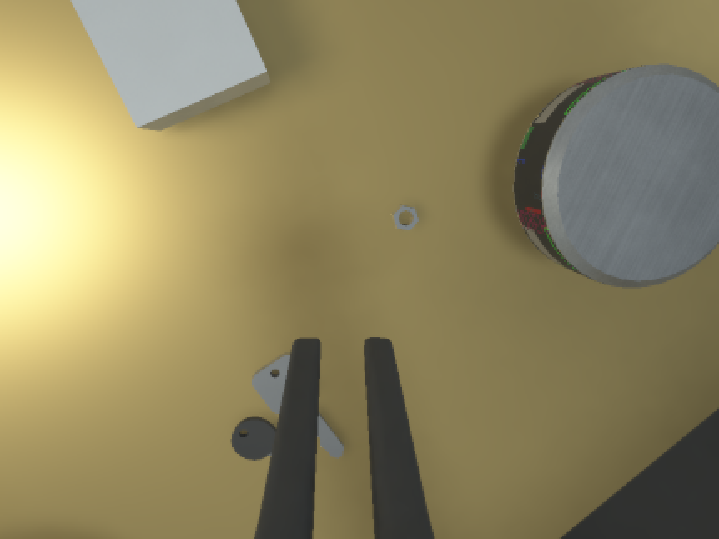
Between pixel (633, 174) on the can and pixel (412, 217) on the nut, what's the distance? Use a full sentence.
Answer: Measured in 3D, the distance from pixel (633, 174) on the can to pixel (412, 217) on the nut is 3.3 in.
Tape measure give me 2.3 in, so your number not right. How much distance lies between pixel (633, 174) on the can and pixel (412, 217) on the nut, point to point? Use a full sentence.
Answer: The 3D distance between pixel (633, 174) on the can and pixel (412, 217) on the nut comes to 2.3 in.
